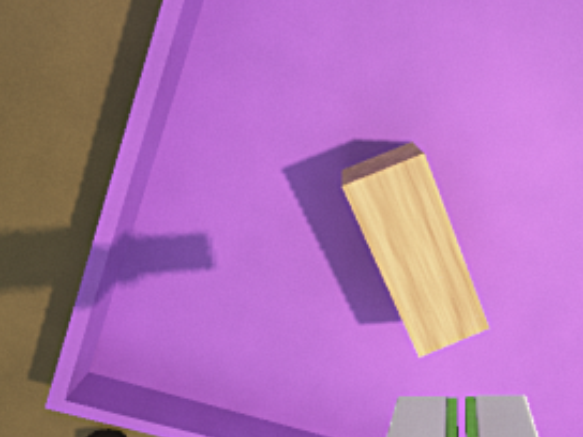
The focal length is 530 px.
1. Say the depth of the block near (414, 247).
17 cm
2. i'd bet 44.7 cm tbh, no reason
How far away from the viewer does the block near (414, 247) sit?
17 cm
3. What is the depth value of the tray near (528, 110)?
18.5 cm
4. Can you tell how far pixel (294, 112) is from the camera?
19.5 cm
